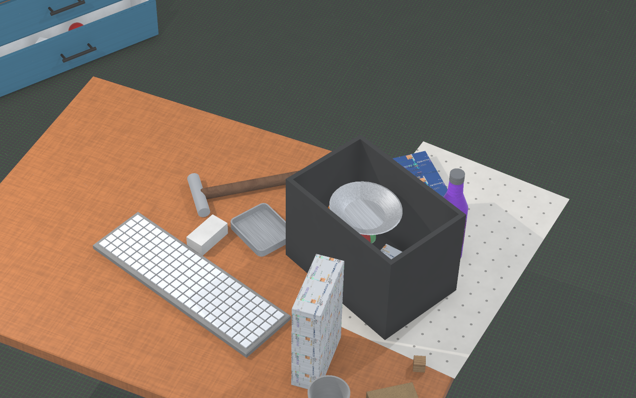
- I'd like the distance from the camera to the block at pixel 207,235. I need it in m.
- Roughly 2.86 m
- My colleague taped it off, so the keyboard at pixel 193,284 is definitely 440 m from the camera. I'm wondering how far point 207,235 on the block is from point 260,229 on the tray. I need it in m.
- Roughly 0.12 m
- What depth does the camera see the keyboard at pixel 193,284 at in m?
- It looks closer to 2.78 m, so I'd double-check that 440 m.
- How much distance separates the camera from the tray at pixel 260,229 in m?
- Roughly 2.91 m
